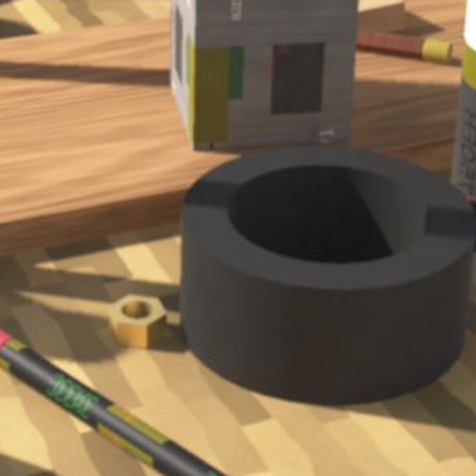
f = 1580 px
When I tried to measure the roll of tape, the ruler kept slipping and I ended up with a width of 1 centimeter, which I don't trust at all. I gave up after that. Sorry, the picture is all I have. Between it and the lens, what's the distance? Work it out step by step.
Physical size ≈ 10.5 cm
Opposite edges: (181, 271), (471, 281)
Size in pixels = sqrt((471 - 181)^2 + (281 - 271)^2) = 290 px
Depth = focal length * physical size / size in pixels = 1580 * 10.5 / 290 = 57.2 cm
